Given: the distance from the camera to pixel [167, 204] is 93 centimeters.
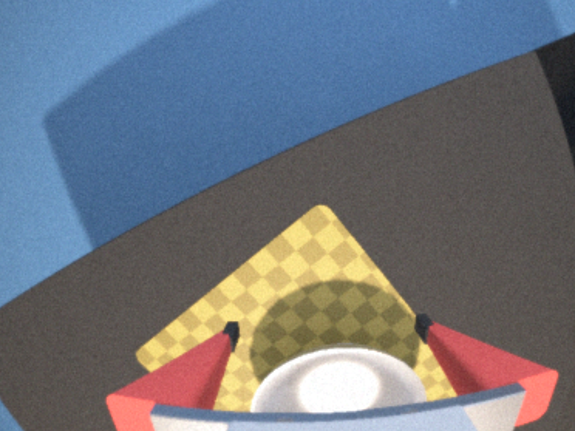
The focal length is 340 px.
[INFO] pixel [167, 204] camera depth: 93 centimeters.
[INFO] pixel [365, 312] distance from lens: 31.7 centimeters.
